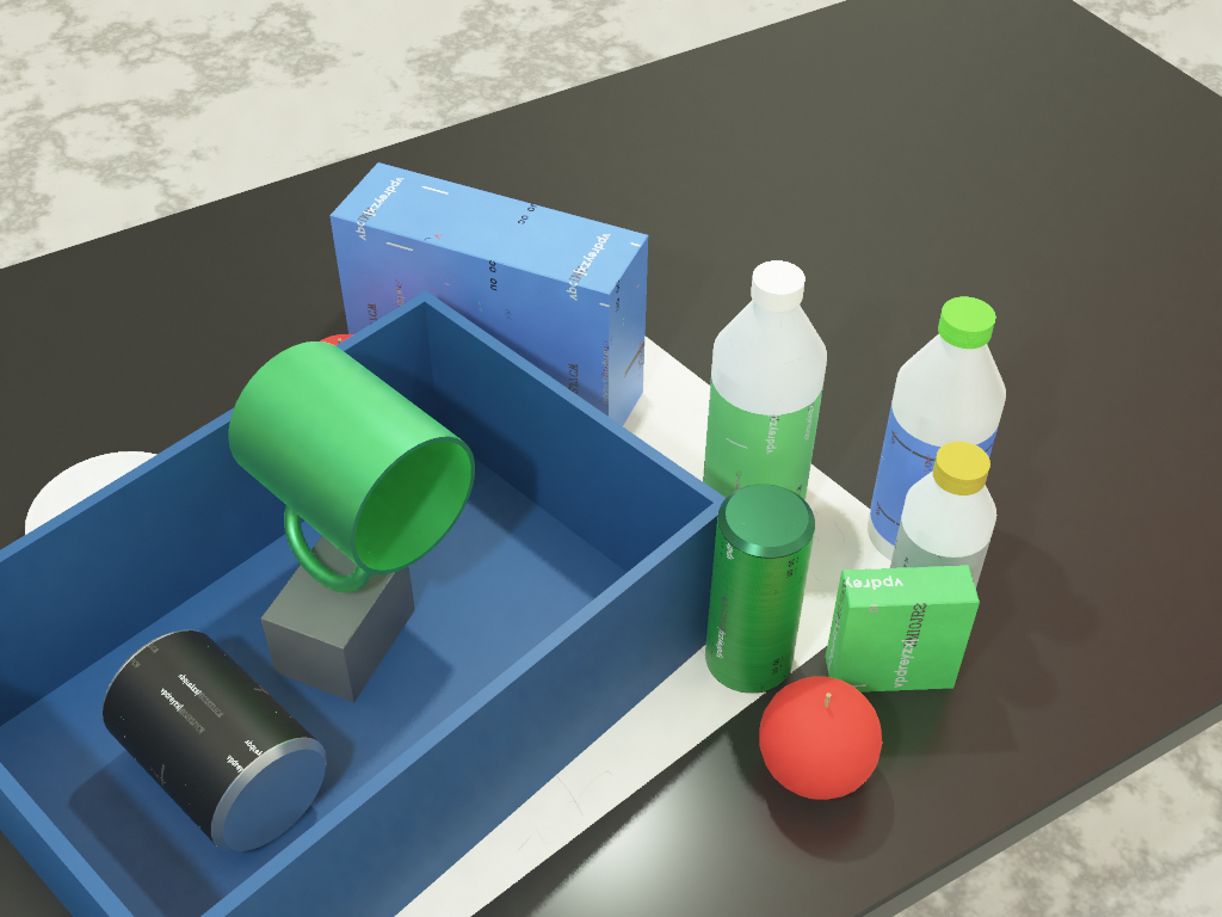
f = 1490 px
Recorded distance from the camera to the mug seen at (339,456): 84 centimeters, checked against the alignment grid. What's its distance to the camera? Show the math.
Distance = 84.0 cm, as given
So the depth is 84.0 cm.
